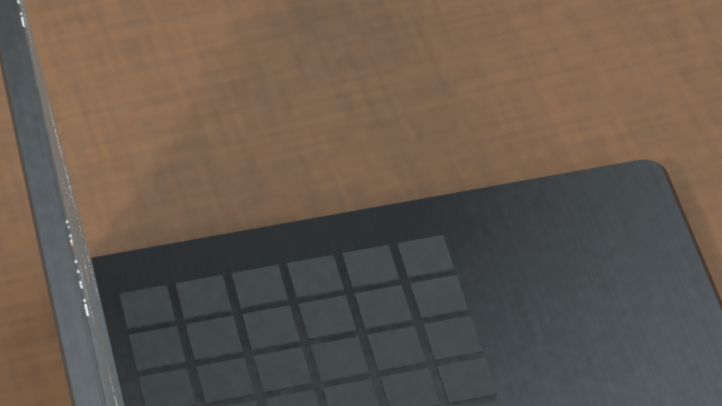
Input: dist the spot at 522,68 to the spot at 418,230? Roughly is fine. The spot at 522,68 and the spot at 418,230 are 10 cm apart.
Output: The direct distance between the spot at 522,68 and the spot at 418,230 works out to 10 cm.
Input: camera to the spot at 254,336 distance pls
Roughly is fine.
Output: The z-distance from the camera to the spot at 254,336 is 98 cm.
